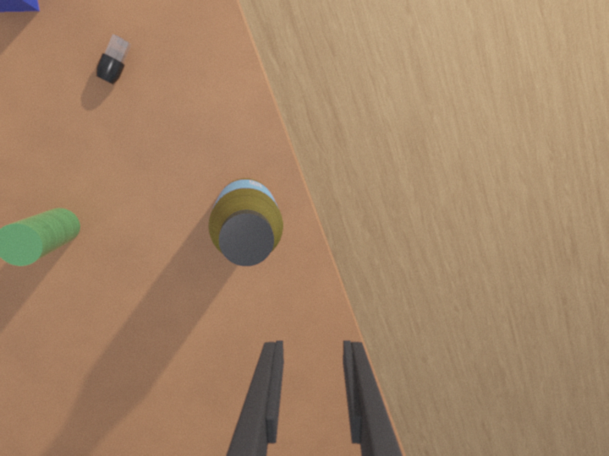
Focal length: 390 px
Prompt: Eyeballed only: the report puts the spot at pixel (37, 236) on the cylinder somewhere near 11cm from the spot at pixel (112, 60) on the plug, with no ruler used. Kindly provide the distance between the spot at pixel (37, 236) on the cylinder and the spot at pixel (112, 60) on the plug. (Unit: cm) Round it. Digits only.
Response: 13

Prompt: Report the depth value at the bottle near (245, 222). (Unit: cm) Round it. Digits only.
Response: 21

